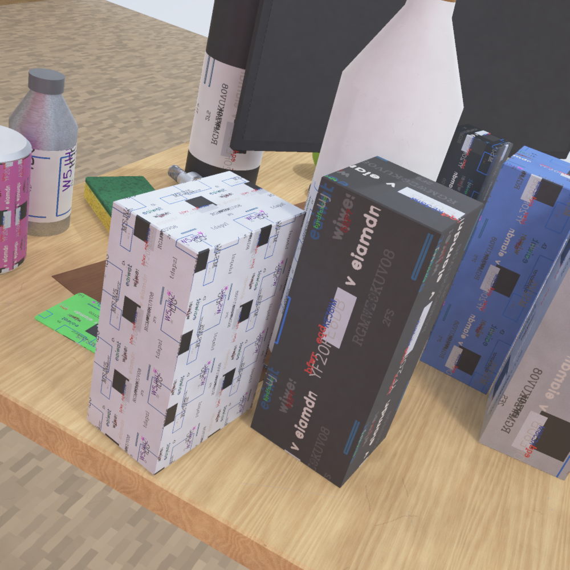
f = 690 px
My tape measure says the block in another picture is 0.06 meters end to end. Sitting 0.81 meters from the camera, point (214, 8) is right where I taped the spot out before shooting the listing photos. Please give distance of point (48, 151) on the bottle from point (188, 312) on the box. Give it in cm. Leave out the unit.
34.2
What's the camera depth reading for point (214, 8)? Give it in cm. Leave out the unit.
81
